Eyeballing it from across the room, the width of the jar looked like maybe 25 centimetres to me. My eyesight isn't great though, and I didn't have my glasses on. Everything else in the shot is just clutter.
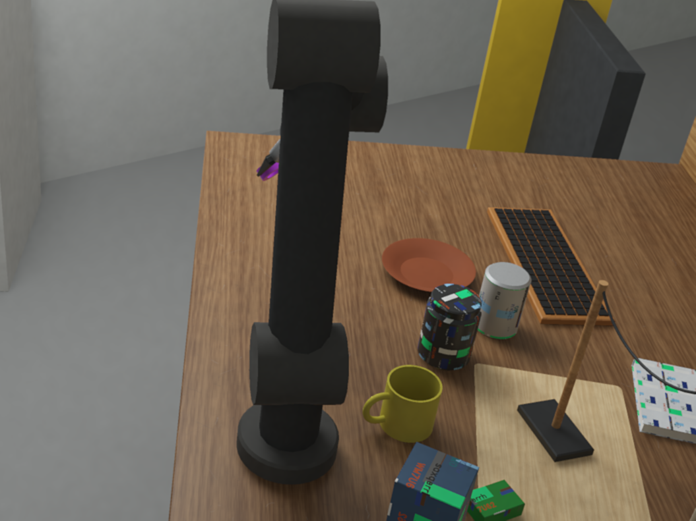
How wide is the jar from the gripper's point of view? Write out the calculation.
Depth ≈ 150.8 cm
Opposite edges: (423, 321), (476, 332)
Size in the image = sqrt((476 - 423)^2 + (332 - 321)^2) = 54 px
Focal length ≈ 980 px
Actual size = depth * size in the image / focal length = 150.8 * 54 / 980 = 8.3 cm
